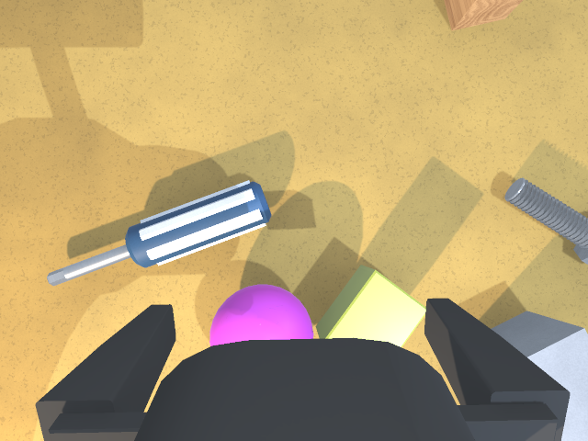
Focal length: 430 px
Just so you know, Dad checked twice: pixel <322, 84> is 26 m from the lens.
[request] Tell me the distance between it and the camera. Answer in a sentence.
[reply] Roughly 26.1 centimeters. The 26 m figure must have the wrong number or unit.
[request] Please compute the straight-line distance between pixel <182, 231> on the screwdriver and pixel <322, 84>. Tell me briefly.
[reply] Looks like 12.1 centimeters.
